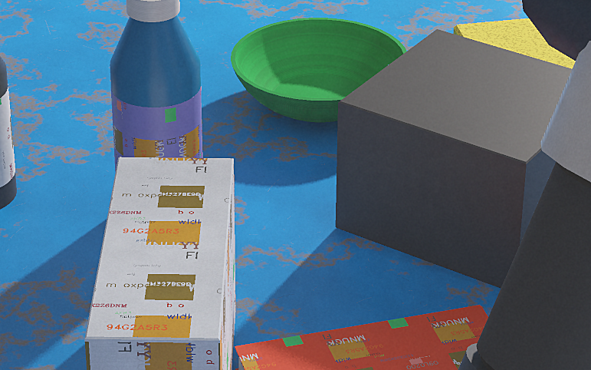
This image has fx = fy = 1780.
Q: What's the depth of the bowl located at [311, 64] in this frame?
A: 1.225 m
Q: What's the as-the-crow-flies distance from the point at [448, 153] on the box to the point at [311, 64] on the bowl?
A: 0.254 m
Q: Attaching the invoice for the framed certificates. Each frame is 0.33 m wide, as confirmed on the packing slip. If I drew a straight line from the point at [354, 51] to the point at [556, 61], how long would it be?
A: 0.14 m
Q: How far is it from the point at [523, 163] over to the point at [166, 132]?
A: 0.204 m
